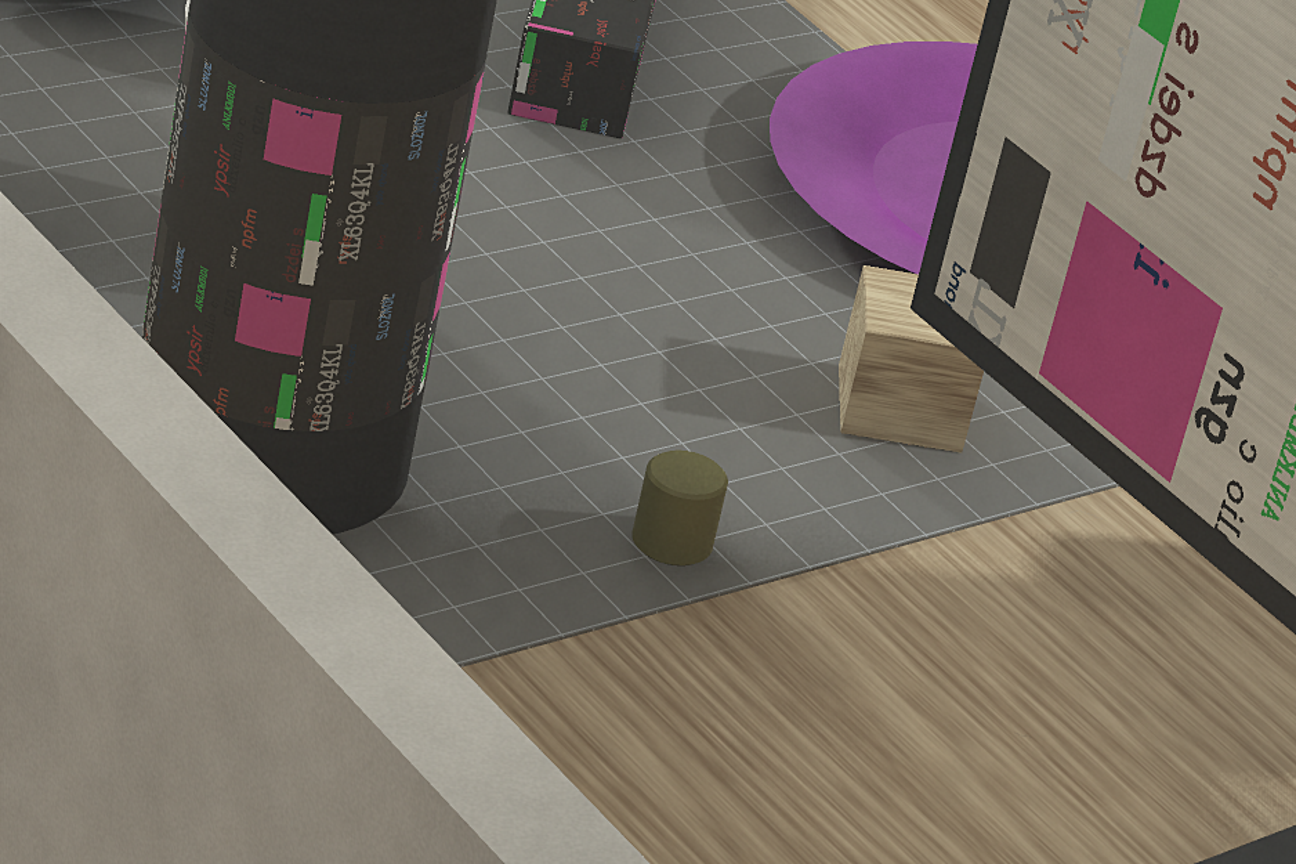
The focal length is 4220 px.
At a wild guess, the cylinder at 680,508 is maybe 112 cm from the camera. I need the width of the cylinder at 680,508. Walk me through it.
Distance ≈ 131.1 cm
Opposite edges: (640, 499), (718, 517)
Size in pixels = √((718 - 640)² + (517 - 499)²) = 80 px
Real size = distance × size in pixels / focal length = 131.1 × 80 / 4220 = 2.5 cm
